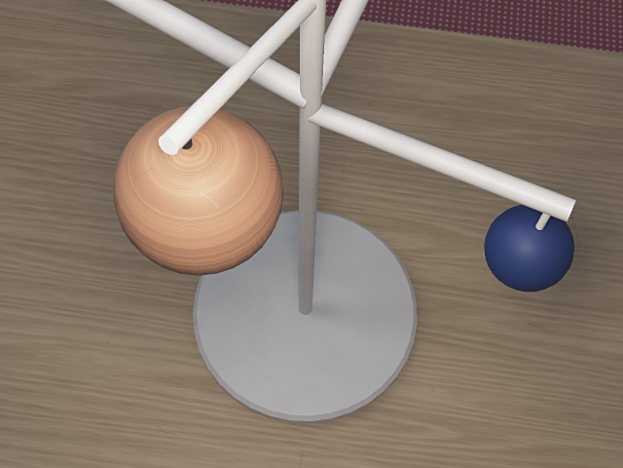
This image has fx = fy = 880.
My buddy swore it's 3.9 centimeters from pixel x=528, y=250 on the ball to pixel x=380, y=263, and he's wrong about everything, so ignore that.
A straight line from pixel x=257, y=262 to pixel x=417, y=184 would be 14.1 centimeters long.
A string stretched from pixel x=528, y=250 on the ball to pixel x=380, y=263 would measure 25.5 centimeters.
